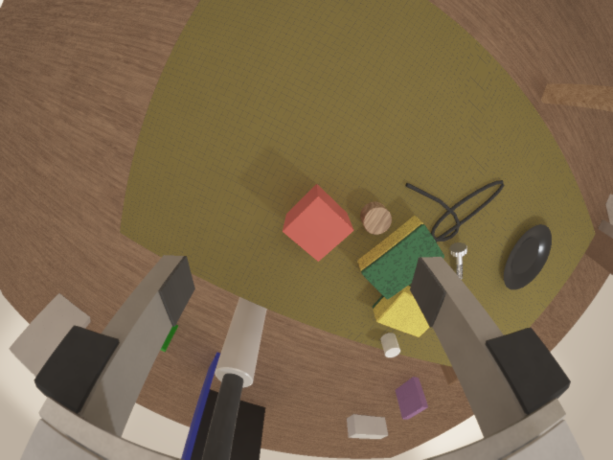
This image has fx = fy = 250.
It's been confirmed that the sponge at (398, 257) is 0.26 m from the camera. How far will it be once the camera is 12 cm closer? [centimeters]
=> 14
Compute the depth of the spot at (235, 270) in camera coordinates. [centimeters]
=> 30.3
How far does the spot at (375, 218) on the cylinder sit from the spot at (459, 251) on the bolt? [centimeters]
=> 12.6
